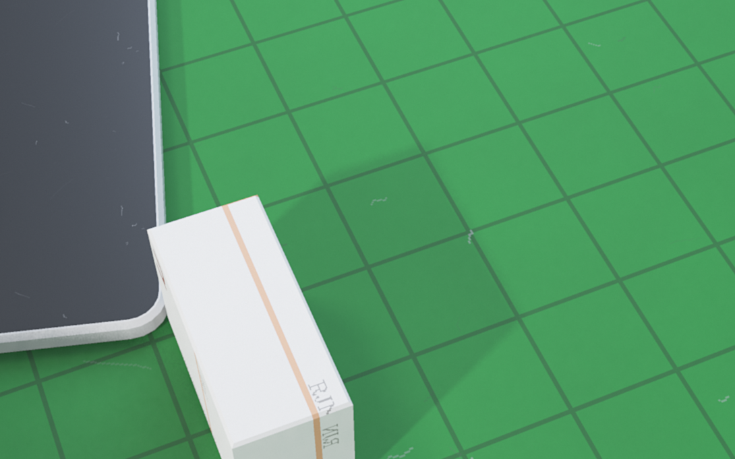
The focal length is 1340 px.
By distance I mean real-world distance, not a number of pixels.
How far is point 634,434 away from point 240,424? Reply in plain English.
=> ~4.3 in
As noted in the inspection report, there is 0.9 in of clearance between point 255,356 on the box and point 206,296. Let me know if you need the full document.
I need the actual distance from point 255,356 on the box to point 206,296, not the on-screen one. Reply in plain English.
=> Straight line: 0.9 in.
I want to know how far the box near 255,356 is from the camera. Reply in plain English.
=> It's 13.5 in away.
